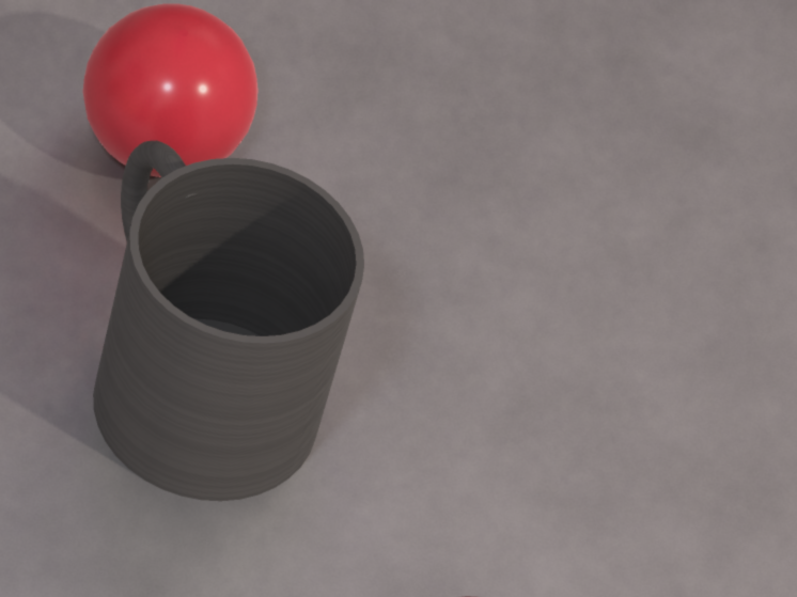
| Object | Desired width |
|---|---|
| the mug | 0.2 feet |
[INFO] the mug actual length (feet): 0.4
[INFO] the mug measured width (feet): 0.3
